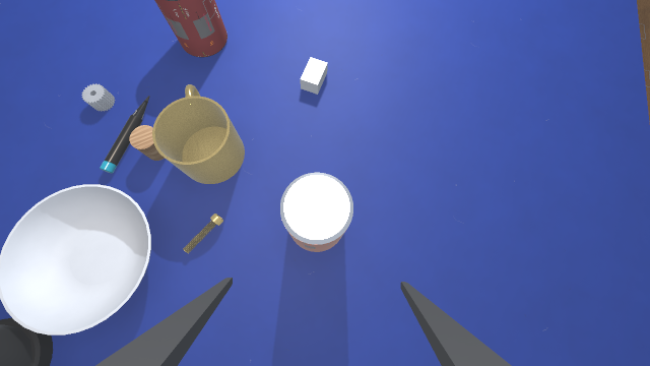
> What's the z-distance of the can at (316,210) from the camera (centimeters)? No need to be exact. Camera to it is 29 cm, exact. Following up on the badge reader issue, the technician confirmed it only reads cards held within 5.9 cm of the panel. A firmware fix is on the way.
29
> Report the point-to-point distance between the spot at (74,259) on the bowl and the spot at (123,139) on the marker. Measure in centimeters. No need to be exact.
16
